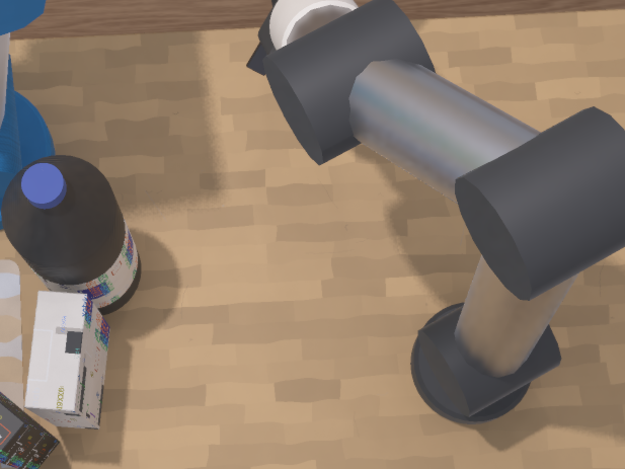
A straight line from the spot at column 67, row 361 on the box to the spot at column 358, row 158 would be 369 mm long.
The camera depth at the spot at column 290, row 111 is 899 mm.
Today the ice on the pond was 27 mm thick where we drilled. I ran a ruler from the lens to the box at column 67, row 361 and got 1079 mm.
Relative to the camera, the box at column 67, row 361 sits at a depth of 1079 mm.
